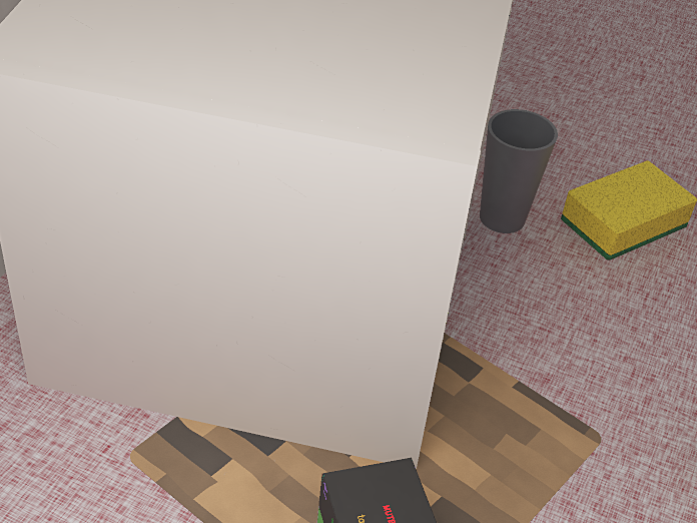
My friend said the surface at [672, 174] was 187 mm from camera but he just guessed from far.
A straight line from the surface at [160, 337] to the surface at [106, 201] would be 125 mm long.
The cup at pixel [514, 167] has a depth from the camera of 991 mm.
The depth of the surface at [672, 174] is 1148 mm.
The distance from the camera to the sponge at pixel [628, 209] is 1037 mm.
